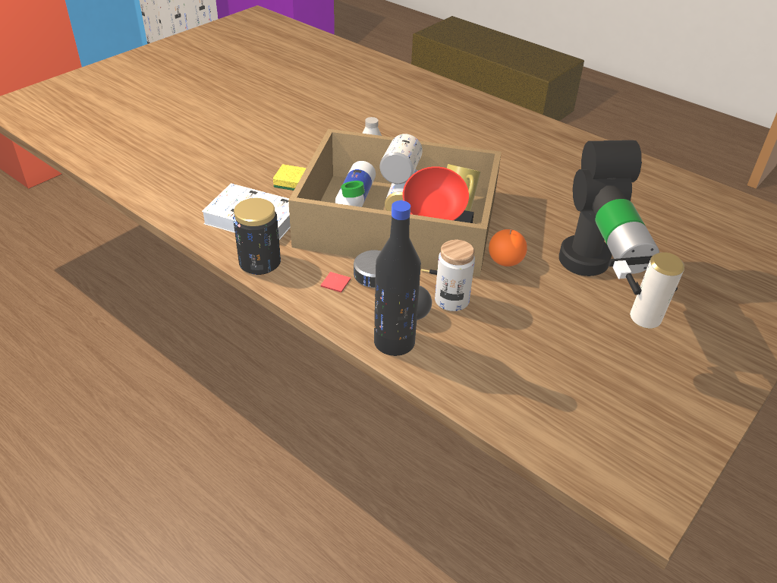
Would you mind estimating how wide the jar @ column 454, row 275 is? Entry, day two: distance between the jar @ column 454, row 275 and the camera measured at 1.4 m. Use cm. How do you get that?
Distance from the camera = 140.0 cm (your figure)
Edges: (437, 273), (472, 277)
Size in the image = sqrt((472 - 437)**2 + (277 - 273)**2) = 35 px
Focal length ~ 750 px
True size = distance from the camera * size in the image / focal length = 140.0 * 35 / 750 = 6.5 cm
